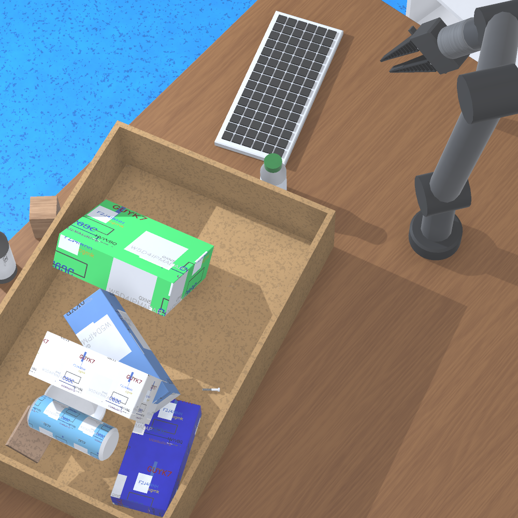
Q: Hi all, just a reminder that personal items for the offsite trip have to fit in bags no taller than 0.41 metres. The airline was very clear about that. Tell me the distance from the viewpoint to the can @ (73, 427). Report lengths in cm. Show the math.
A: Real size ≈ 14.1 cm
Opposite edges: (30, 407), (115, 447)
Apparent size = √((115 - 30)² + (447 - 407)²) = 94 px
Focal length ≈ 1500 px
Depth = focal length × real size / apparent size = 1500 × 14.1 / 94 = 225.0 cm
